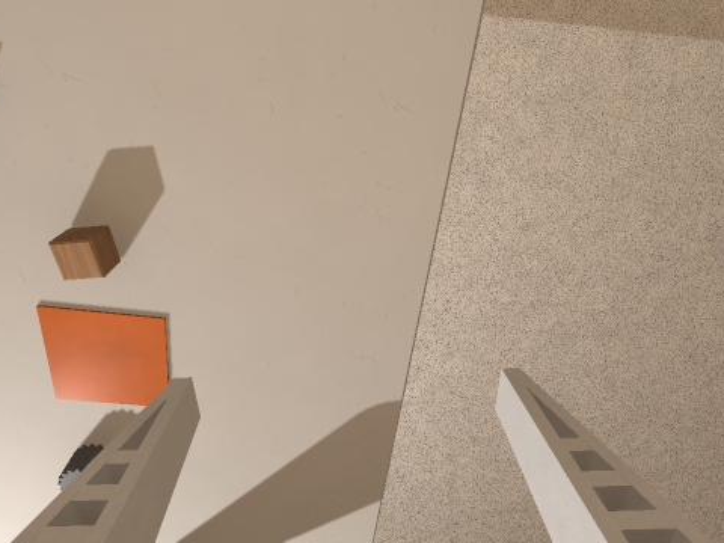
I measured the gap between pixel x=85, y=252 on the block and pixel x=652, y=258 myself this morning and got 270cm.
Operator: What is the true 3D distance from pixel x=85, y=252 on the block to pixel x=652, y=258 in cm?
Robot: 270 centimetres
